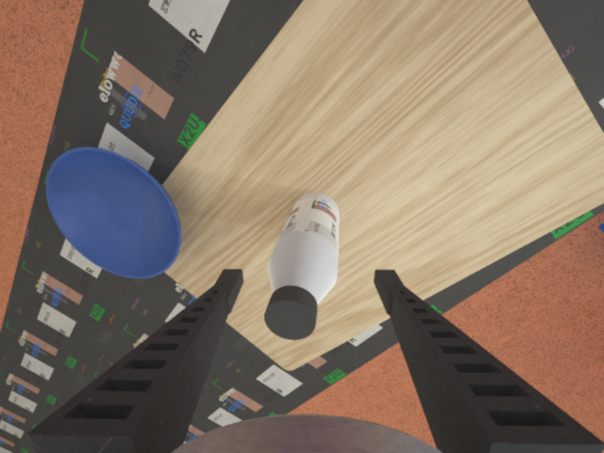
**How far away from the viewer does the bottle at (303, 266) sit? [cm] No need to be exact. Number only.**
17

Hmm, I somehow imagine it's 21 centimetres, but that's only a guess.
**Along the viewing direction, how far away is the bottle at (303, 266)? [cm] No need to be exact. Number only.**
17

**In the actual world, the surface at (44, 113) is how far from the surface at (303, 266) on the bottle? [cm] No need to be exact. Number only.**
169

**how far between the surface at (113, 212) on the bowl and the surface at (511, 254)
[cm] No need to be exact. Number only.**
47

